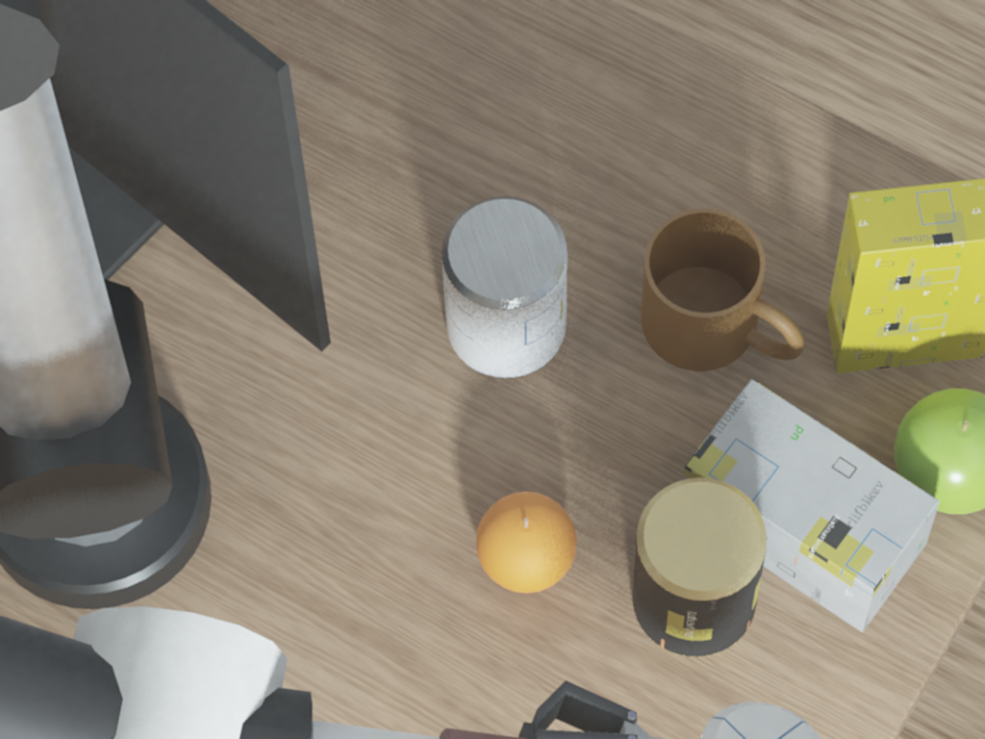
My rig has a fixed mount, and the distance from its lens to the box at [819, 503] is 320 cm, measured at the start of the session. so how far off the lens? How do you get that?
Depth = 320.0 cm (as stated)
No estimate is needed, so the answer is 320.0 cm.
